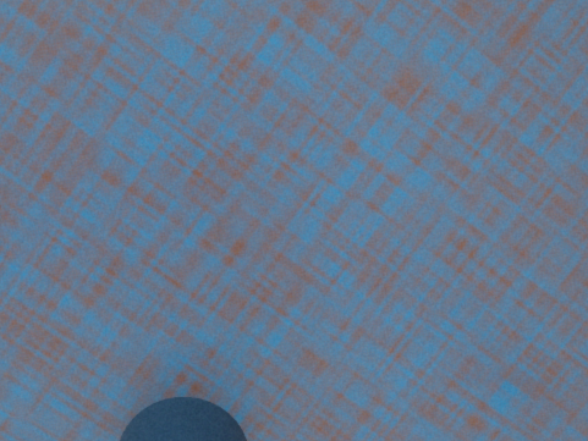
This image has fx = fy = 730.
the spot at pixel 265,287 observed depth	112 mm
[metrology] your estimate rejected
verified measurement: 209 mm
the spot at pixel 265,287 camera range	209 mm
